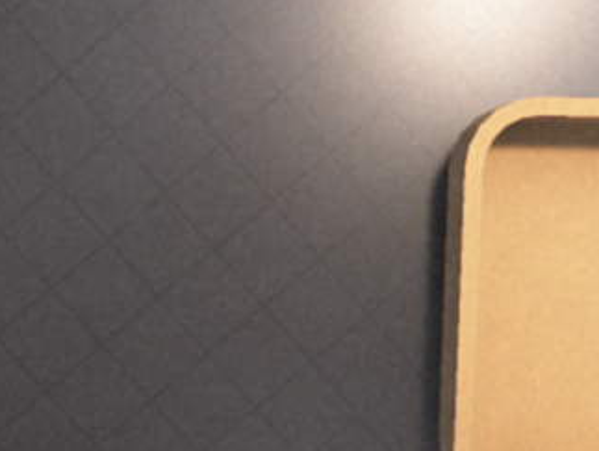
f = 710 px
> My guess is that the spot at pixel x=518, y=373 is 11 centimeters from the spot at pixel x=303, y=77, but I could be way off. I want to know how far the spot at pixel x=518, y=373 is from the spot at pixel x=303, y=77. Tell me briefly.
Straight line: 12.5 centimeters.
